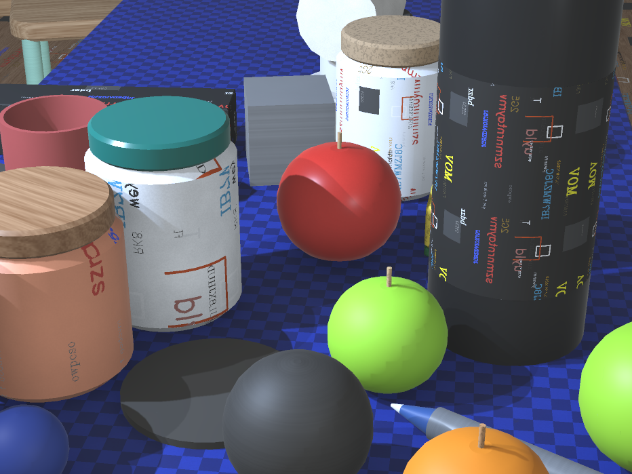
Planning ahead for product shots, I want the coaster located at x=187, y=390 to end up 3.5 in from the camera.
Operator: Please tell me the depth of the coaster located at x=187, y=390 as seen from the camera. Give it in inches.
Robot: 23.3
